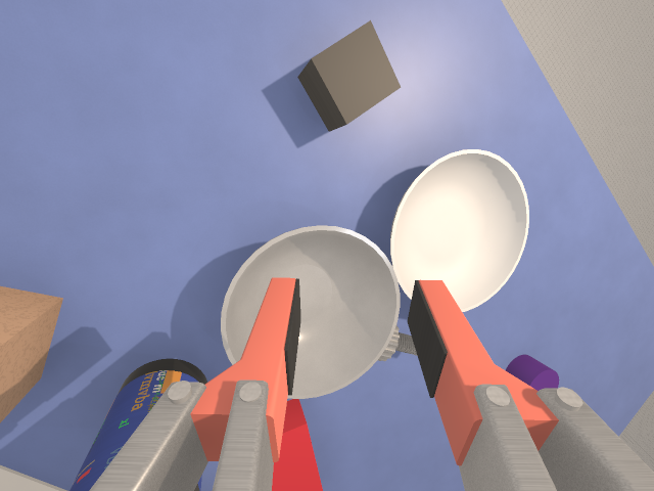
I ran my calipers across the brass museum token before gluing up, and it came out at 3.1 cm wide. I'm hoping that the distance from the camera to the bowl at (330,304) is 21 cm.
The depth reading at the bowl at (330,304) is 26 cm.
